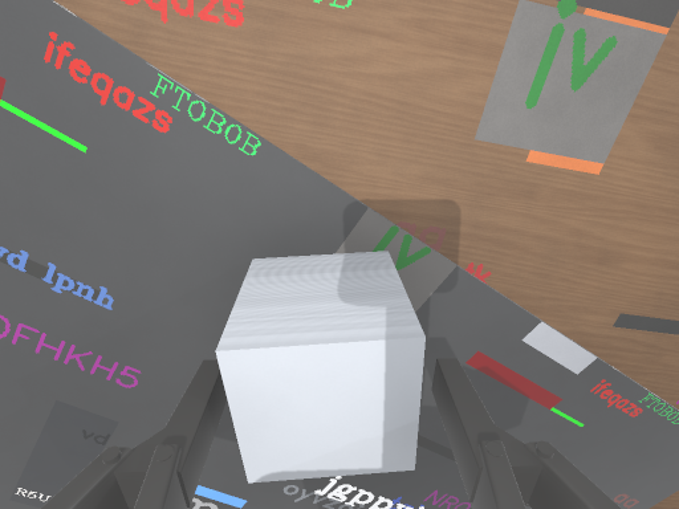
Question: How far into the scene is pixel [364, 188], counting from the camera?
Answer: 15.3 centimetres.

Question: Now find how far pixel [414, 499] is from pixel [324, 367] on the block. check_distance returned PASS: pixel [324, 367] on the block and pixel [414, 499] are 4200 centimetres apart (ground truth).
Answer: 4200 centimetres can't be right. It looks like about 20.7 centimetres.

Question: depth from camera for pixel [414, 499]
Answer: 24.9 centimetres.

